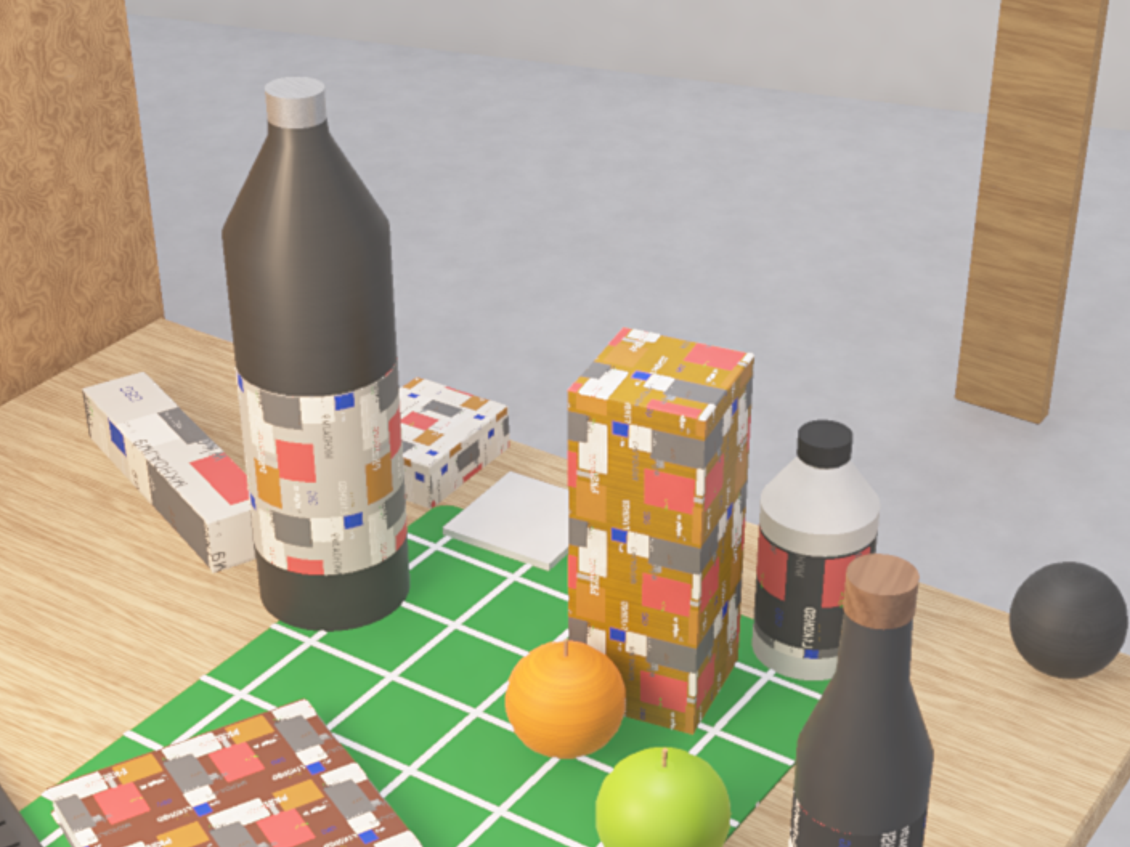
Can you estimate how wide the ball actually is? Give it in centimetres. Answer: Close to 6.4 centimetres.
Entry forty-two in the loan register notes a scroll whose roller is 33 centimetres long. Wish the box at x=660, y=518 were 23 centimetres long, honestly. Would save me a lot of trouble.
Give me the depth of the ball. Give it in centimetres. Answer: Looks like 112.1 centimetres.
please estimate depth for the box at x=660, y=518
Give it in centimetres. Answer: The depth is 103.7 centimetres.
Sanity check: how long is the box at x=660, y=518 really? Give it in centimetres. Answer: About 21.2 centimetres.
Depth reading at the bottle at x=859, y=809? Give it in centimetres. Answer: It's about 86.9 centimetres away.
